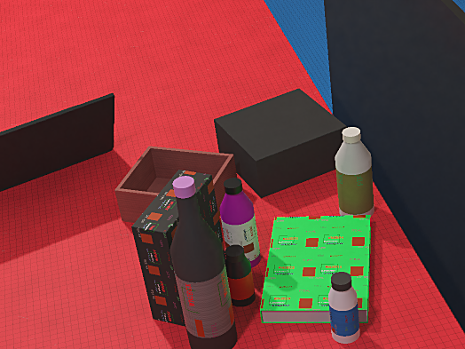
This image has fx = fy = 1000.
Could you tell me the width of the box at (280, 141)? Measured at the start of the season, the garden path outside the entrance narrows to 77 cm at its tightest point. ~21 cm
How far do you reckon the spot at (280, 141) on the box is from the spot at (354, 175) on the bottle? ~20 cm
